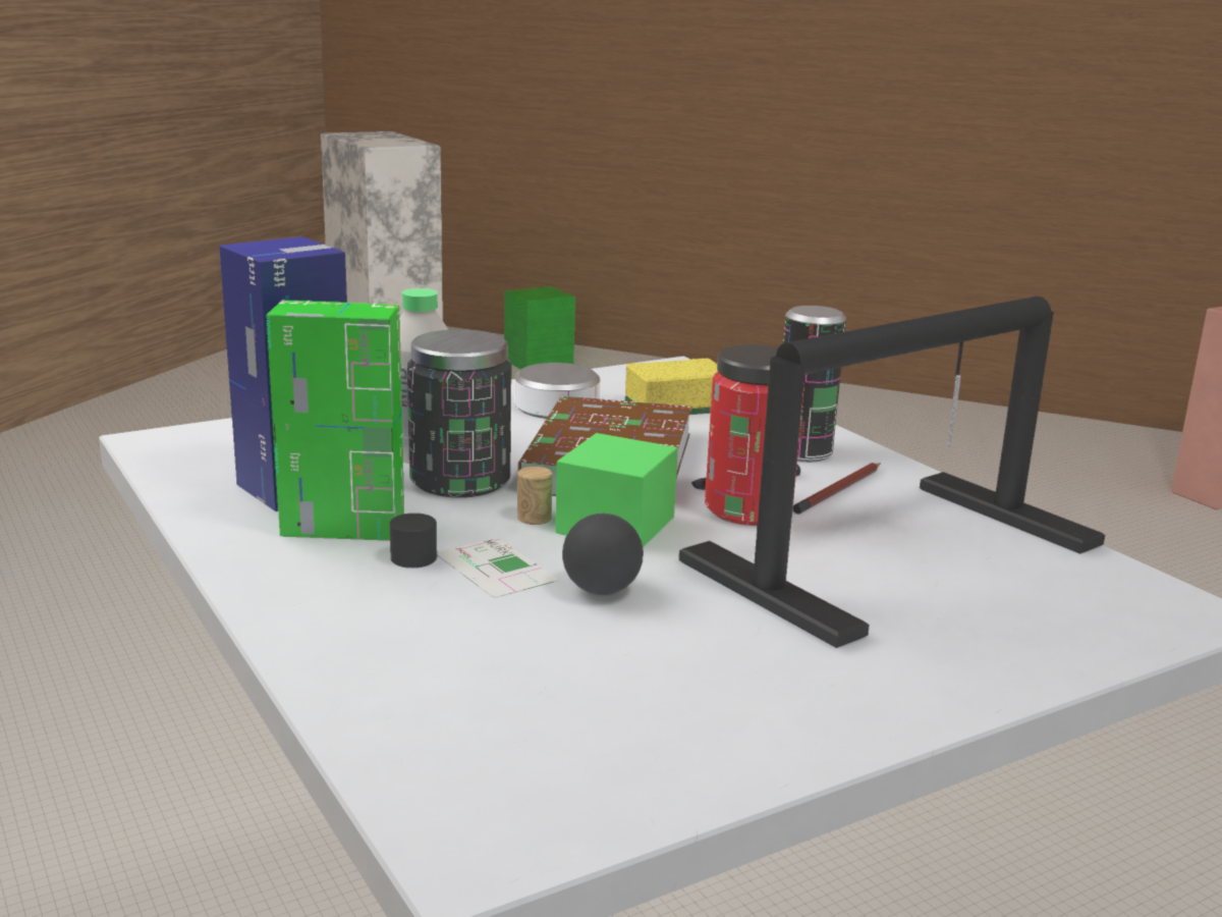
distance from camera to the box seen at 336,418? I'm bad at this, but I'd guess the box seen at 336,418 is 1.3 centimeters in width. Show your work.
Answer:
True size ≈ 9.3 cm
Endpoints: (273, 422), (401, 419)
Apparent size = √((401 − 273)² + (422 − 419)²) = 128 px
Focal length ≈ 1290 px
Distance = focal length × true size / apparent size = 1290 × 9.3 / 128 = 93.7 cm
